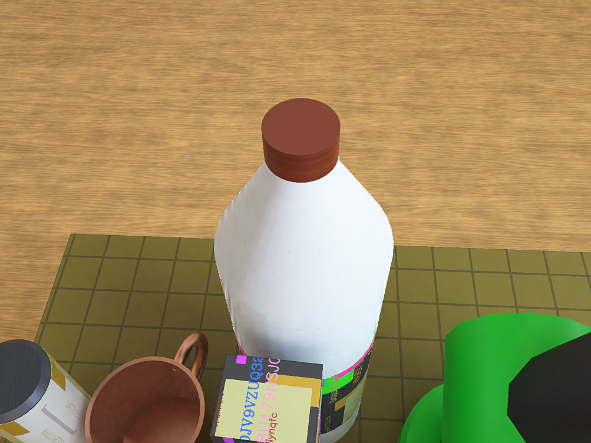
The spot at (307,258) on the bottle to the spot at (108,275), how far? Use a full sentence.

Taking depth into account, the spot at (307,258) on the bottle and the spot at (108,275) are 13.9 inches apart.

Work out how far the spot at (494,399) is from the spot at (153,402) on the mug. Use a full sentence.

The distance from the spot at (153,402) on the mug to the spot at (494,399) is 10.9 inches.

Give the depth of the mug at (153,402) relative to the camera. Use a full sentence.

The depth of the mug at (153,402) is 18.4 inches.

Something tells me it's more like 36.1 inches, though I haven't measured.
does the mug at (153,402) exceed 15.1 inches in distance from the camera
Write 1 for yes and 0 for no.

1

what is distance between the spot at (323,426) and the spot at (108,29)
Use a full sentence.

The direct distance between the spot at (323,426) and the spot at (108,29) works out to 72.2 inches.

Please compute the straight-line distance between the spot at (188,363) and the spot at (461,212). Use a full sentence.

The spot at (188,363) and the spot at (461,212) are 43.4 inches apart.

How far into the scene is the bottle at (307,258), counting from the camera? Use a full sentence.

The range from the camera to the bottle at (307,258) is 9.5 inches.

